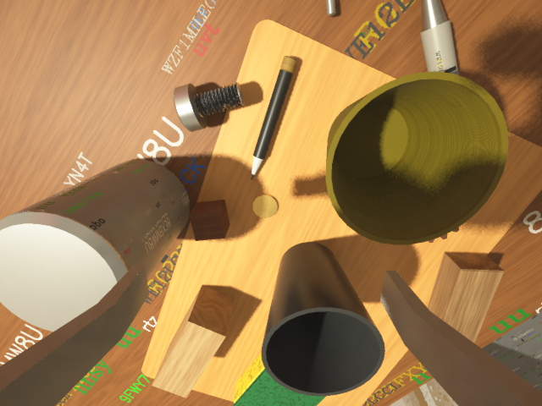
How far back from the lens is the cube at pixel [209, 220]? 21.7 centimetres
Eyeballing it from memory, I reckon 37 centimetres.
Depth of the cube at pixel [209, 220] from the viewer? 21.7 centimetres
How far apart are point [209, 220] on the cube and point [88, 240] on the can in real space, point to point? 9.5 centimetres
